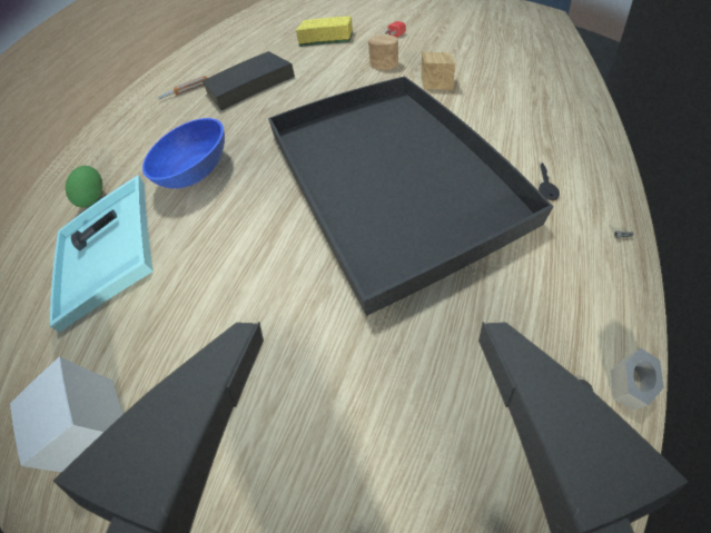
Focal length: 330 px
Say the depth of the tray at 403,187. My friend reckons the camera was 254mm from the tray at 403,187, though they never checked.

The camera sees the tray at 403,187 at a depth of 294mm.

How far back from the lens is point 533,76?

Point 533,76 has a depth from the camera of 408mm.

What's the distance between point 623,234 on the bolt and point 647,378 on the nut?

Taking depth into account, point 623,234 on the bolt and point 647,378 on the nut are 141mm apart.

